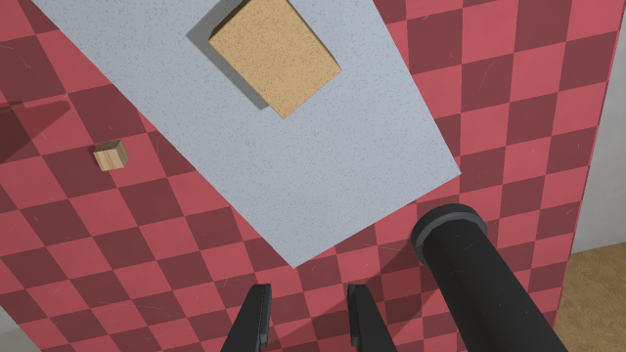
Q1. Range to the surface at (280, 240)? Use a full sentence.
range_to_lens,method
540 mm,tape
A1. The surface at (280, 240) has a depth from the camera of 540 mm.

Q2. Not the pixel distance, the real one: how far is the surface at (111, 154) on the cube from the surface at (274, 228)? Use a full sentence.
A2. From the surface at (111, 154) on the cube to the surface at (274, 228) it is 213 mm.

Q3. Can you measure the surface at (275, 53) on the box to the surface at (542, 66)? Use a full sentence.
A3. The surface at (275, 53) on the box and the surface at (542, 66) are 309 mm apart.

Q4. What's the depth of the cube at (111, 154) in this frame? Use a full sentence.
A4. The cube at (111, 154) has a depth from the camera of 424 mm.

